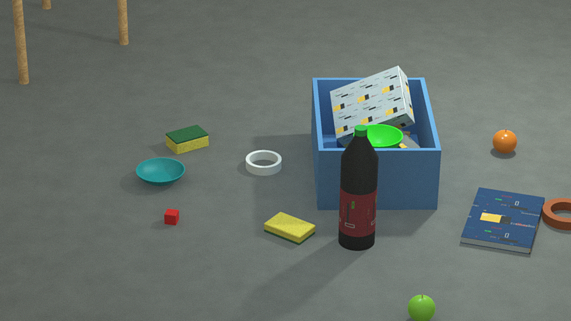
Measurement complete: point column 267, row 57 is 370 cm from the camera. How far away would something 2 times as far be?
740 cm
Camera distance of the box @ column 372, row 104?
about 317 cm
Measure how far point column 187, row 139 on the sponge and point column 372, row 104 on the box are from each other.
about 42 cm
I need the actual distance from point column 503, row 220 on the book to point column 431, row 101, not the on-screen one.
about 57 cm
